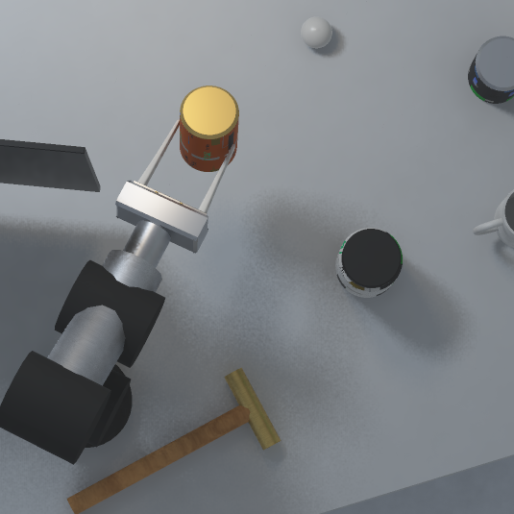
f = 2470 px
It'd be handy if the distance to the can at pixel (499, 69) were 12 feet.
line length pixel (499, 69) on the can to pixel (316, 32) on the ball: 0.8 feet
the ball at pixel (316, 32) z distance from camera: 10.9 feet
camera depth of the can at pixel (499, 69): 10.7 feet
